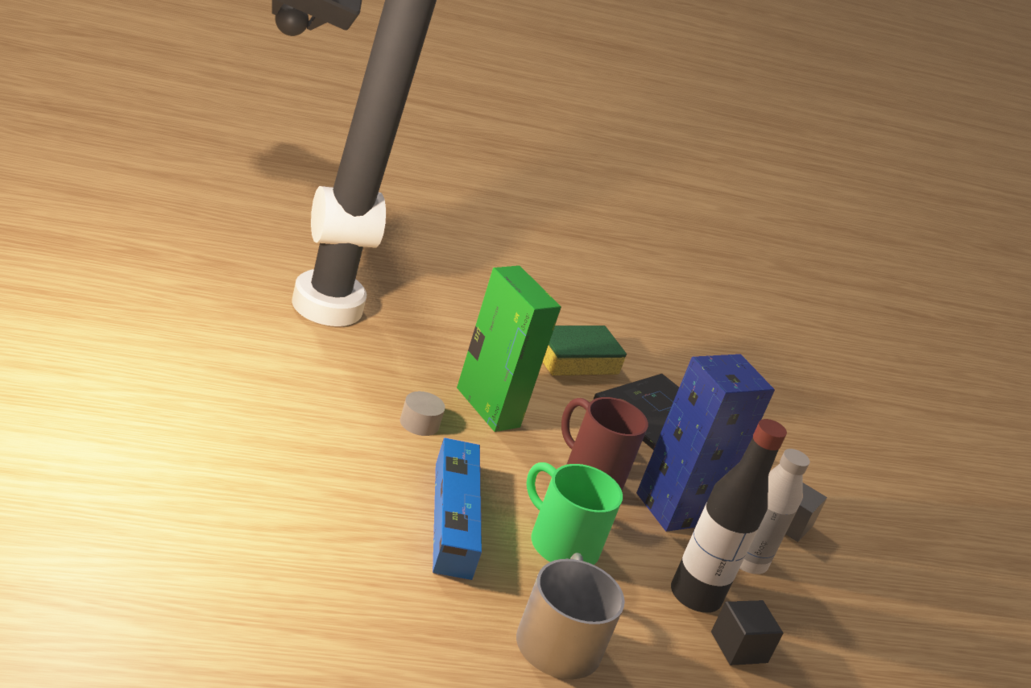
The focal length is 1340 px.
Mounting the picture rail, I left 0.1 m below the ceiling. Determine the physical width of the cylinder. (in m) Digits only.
0.05
